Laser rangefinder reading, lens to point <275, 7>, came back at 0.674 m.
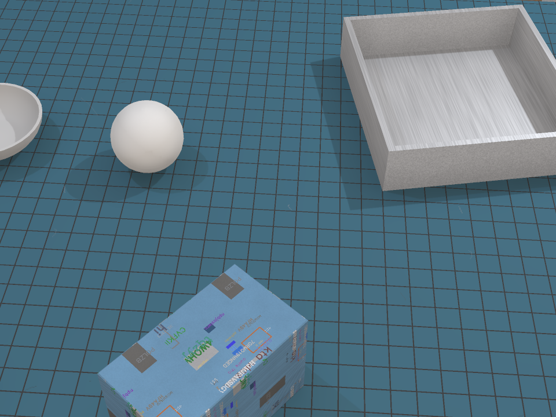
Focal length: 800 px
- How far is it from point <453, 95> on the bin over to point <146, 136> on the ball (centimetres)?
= 23.5
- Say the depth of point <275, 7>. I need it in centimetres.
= 67.4
